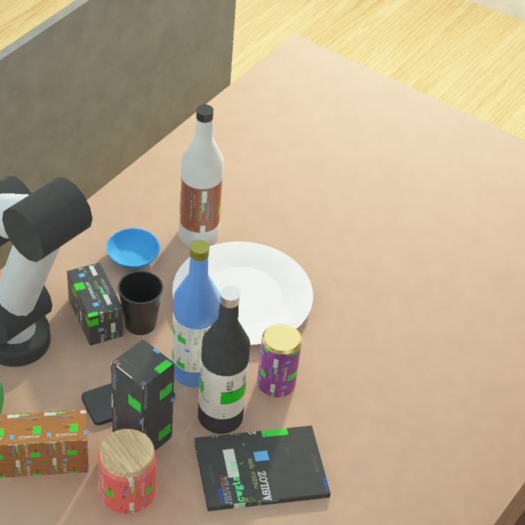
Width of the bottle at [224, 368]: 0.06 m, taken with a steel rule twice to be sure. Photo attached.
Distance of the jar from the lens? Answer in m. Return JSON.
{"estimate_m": 1.55}

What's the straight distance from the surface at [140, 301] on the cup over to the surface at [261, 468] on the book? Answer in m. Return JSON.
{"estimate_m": 0.32}

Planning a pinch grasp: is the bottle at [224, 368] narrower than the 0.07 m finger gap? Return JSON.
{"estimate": true}

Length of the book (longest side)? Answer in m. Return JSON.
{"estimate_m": 0.16}

